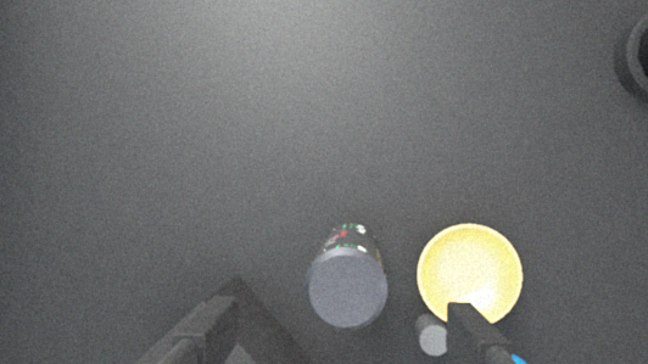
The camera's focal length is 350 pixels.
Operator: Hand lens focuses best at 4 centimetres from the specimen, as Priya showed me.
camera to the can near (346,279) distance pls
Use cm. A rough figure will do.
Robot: ~22 centimetres
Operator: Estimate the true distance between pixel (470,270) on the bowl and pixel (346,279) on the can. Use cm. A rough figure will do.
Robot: ~18 centimetres
